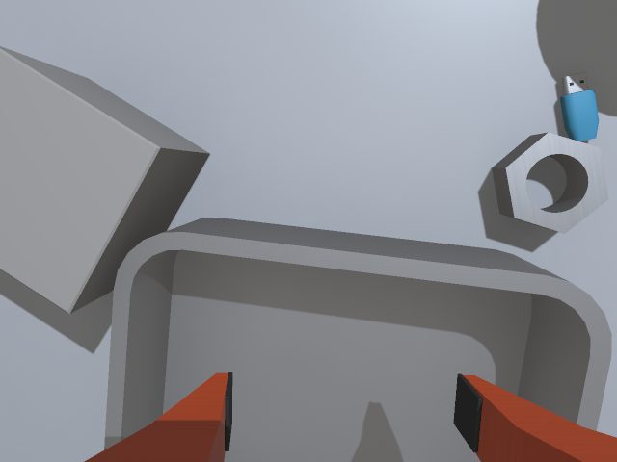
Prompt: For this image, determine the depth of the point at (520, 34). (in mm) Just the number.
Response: 197

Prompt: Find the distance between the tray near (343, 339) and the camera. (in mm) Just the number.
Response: 212

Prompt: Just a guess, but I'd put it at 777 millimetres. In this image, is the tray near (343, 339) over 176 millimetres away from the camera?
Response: yes

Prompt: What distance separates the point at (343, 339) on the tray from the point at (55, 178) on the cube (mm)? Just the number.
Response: 128

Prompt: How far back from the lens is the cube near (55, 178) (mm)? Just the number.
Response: 150

